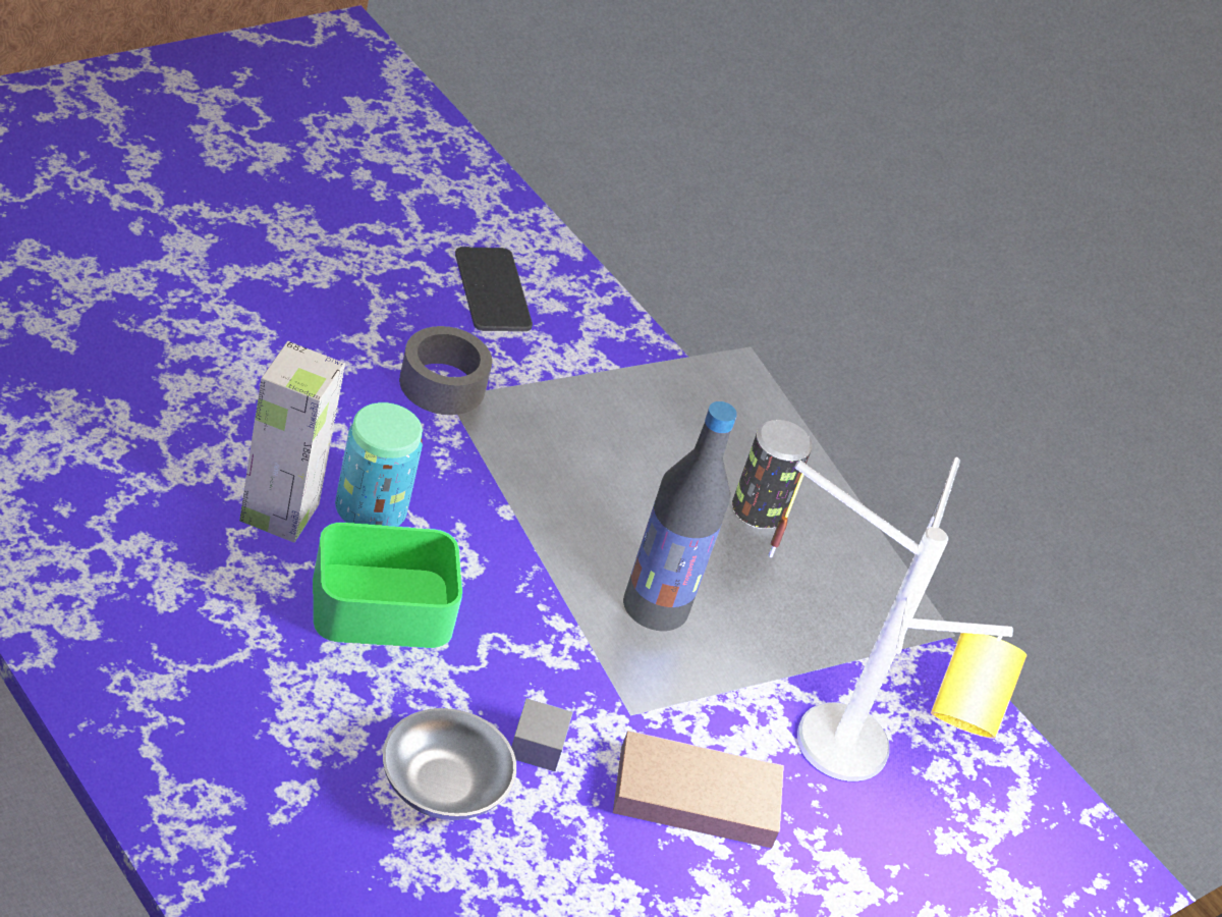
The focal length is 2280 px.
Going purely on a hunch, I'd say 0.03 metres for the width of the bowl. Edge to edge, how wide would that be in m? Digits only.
0.13
